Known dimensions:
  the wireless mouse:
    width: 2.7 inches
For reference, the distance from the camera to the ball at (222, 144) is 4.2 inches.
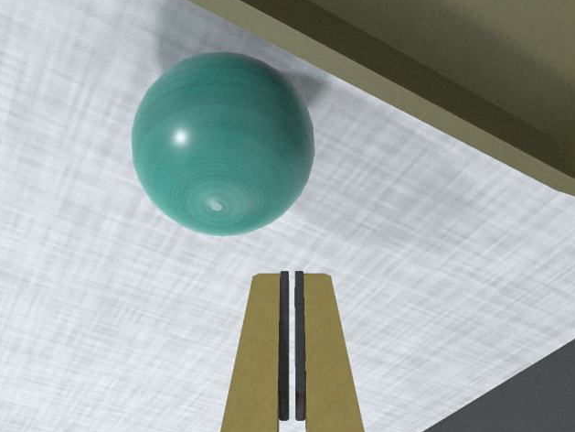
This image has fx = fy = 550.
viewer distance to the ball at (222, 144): 4.2 inches.
